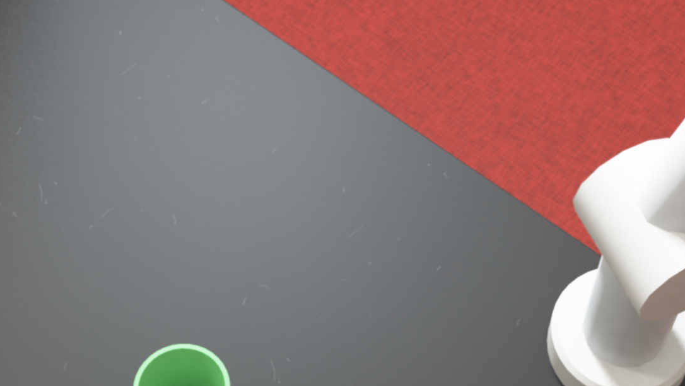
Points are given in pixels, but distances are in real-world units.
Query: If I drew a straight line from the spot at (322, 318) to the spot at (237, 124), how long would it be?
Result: approx. 0.187 m
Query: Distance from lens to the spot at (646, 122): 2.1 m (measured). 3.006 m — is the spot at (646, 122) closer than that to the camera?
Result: yep
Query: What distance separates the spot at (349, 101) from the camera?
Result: approx. 1.304 m
